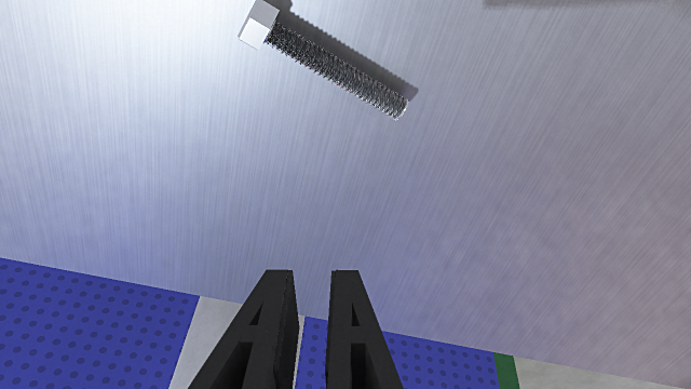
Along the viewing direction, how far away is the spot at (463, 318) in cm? 30.5
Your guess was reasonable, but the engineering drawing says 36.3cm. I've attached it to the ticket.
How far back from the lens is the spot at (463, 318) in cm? 36.3
